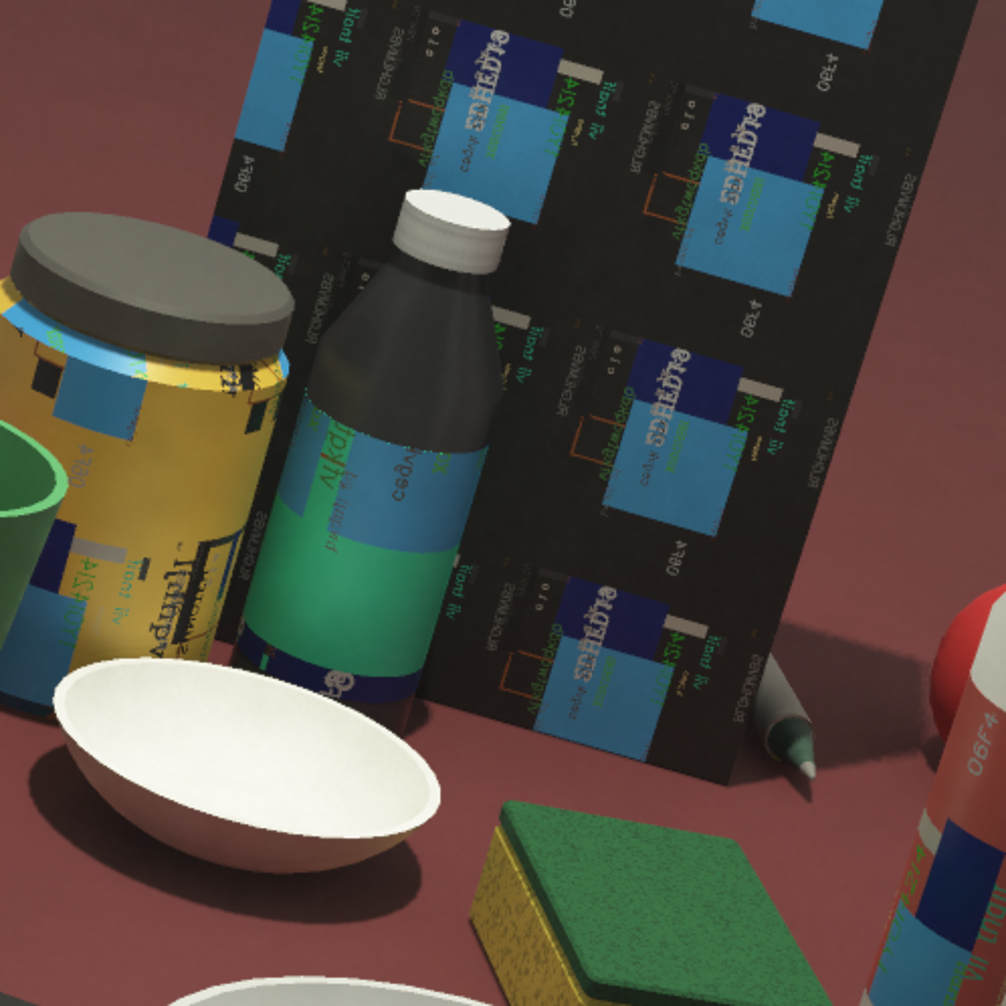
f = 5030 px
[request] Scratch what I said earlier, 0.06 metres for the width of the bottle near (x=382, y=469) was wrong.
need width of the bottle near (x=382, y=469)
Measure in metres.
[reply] That'd be about 0.05 metres.
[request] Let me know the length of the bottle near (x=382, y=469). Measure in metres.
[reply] 0.14 metres or so.
